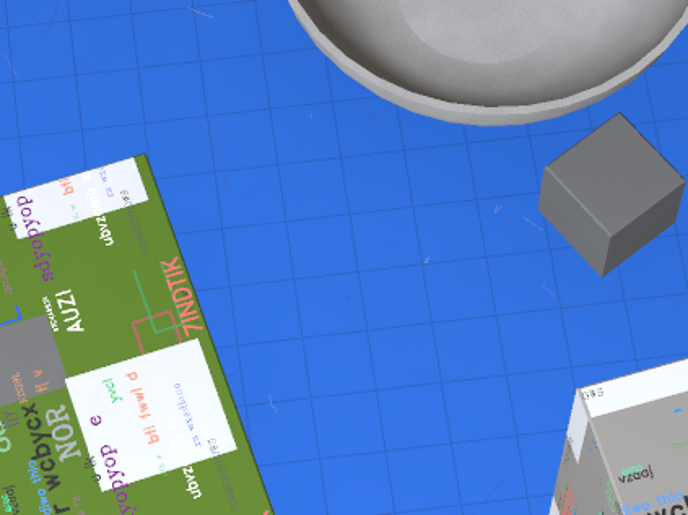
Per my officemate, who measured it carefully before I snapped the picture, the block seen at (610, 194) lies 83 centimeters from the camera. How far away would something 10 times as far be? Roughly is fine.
830 centimeters
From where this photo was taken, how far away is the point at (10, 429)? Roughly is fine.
about 78 centimeters
